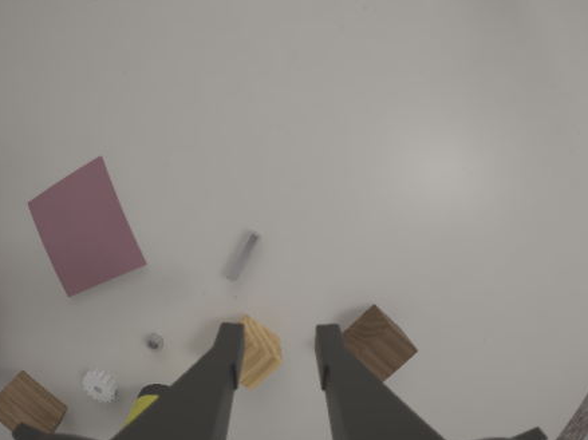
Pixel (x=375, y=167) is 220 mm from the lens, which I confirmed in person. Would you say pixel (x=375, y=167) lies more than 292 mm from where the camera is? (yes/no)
no
